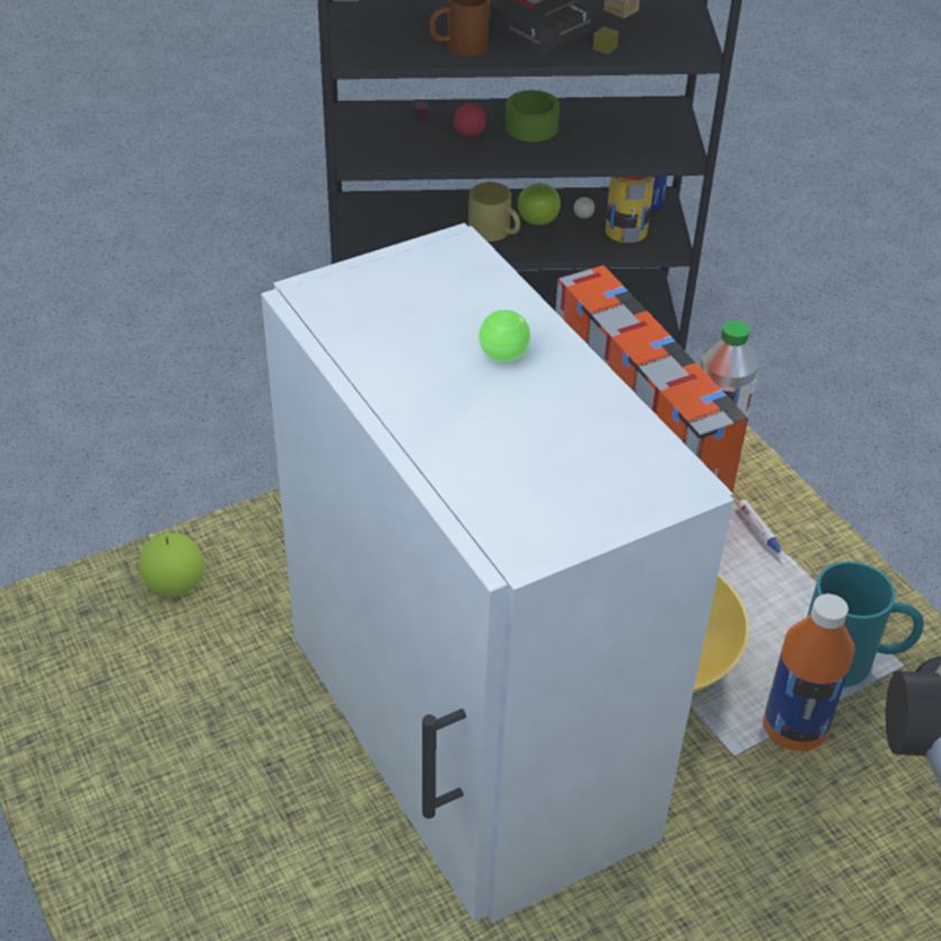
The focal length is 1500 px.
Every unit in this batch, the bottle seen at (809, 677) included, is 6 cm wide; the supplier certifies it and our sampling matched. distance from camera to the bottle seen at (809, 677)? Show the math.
Real size ≈ 6.0 cm (as stated)
Endpoints: (779, 661), (844, 683)
Apparent size = √((844 − 779)² + (683 − 661)²) = 69 px
Depth = focal length × real size / apparent size = 1500 × 6.0 / 69 = 130.4 cm
